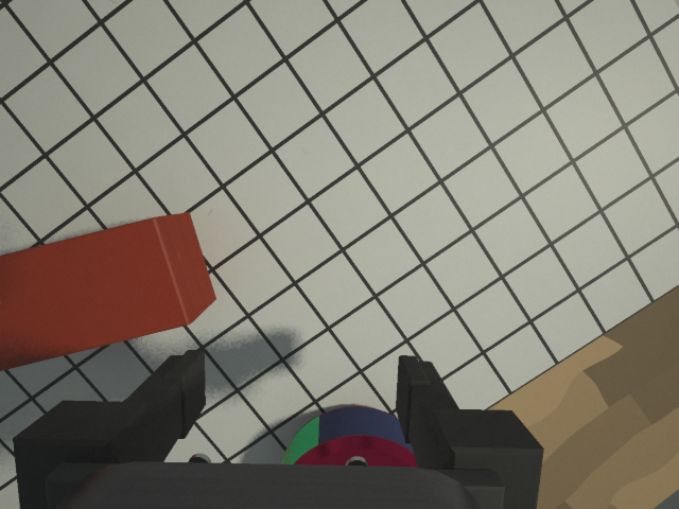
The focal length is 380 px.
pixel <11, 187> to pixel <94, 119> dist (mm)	56
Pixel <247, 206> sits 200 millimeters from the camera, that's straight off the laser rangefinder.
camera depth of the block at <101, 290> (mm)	162
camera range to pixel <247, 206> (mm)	200
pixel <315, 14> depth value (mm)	186
